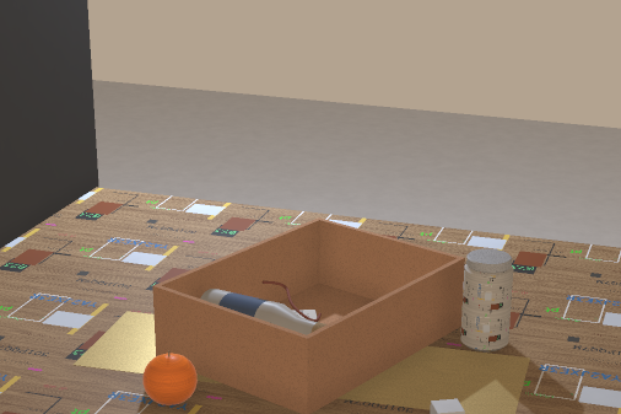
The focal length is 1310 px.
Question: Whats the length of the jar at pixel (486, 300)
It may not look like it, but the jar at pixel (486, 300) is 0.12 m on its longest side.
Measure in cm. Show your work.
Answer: Actual span = 12.0 cm (from the question)
No estimate is needed, so the answer is 12.0 cm.
